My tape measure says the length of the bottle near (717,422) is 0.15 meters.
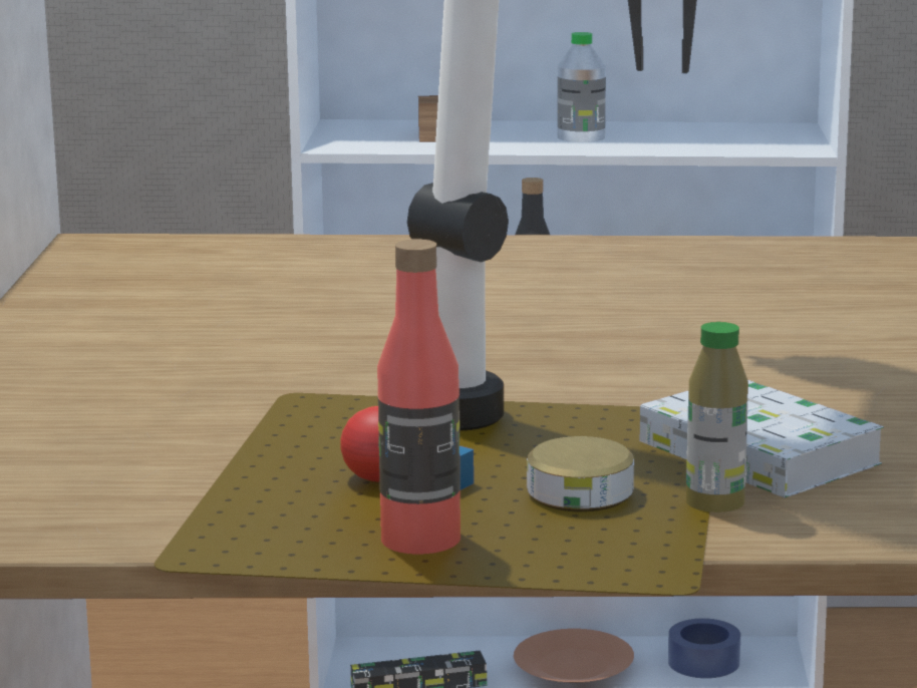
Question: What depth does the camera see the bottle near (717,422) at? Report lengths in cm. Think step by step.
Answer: Actual size ~ 15.0 cm (as stated)
Opposite edges: (715, 512), (720, 322)
Size in the image = sqrt((720 - 715)**2 + (512 - 322)**2) = 190 px
Focal length ~ 2100 px
Depth = focal length * actual size / size in the image = 2100 * 15.0 / 190 = 165.8 cm
